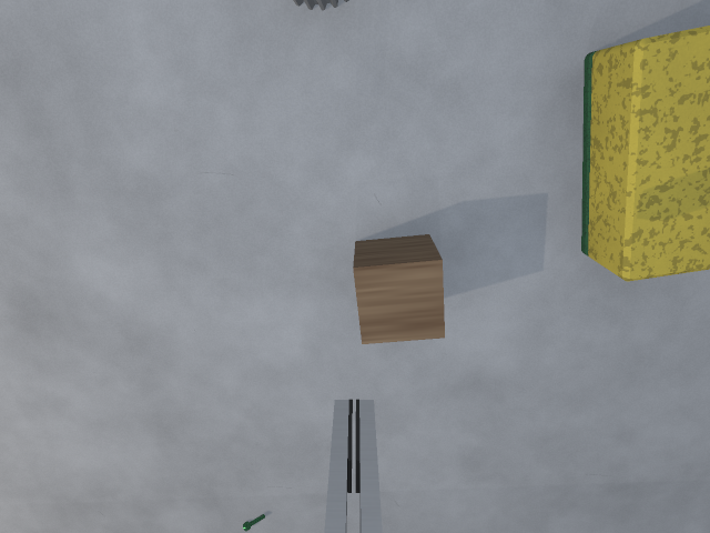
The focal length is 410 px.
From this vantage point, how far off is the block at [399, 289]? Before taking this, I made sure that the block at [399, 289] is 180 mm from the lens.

180 mm

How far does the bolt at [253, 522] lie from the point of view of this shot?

285 mm

